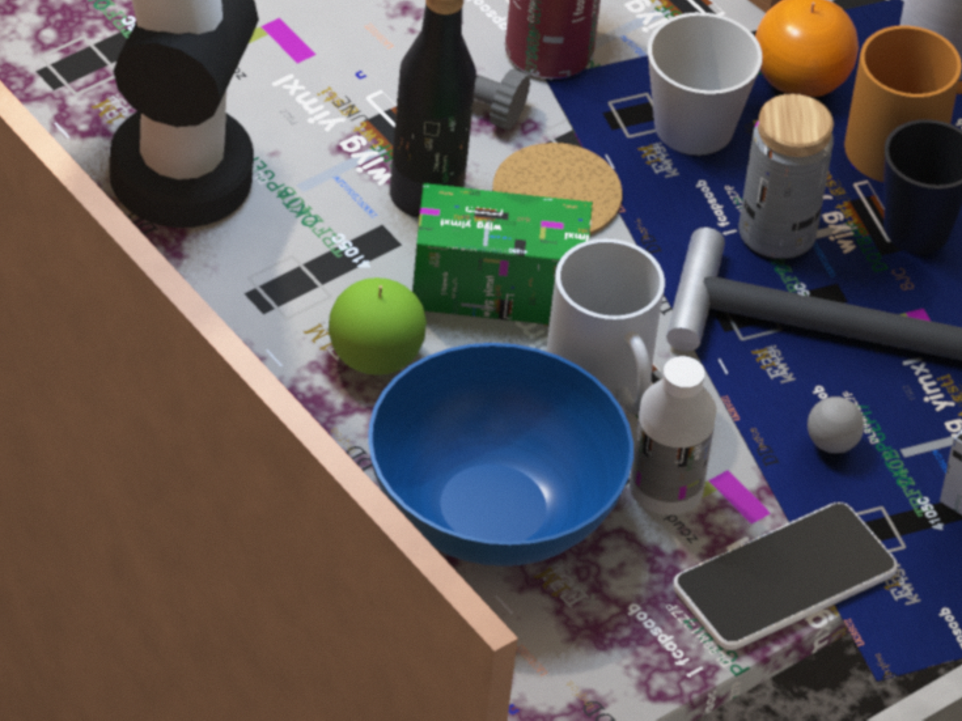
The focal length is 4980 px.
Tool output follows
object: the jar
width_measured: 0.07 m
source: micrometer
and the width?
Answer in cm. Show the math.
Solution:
Actual size ≈ 7.0 cm, as given
There's nothing to calculate: the width is 7.0 cm.
